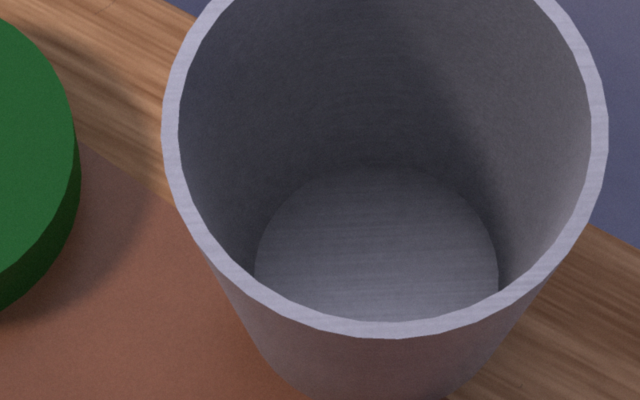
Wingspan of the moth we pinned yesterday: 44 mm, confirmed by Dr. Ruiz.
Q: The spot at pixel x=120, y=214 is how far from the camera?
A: 585 mm
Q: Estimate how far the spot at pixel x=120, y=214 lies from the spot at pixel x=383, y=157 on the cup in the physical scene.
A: 55 mm
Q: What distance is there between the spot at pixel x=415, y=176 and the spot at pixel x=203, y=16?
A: 87 mm
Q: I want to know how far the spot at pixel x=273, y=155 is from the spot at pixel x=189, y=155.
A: 53 mm
